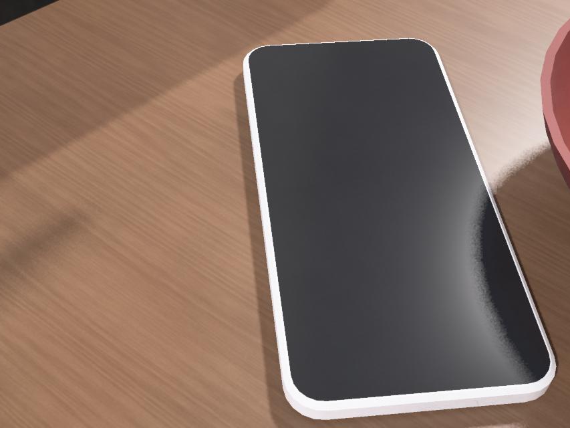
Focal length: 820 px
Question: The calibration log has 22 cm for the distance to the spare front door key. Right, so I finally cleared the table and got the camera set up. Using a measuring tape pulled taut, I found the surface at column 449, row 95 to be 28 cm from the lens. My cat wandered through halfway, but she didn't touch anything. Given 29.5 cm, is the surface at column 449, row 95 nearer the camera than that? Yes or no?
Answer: Yes

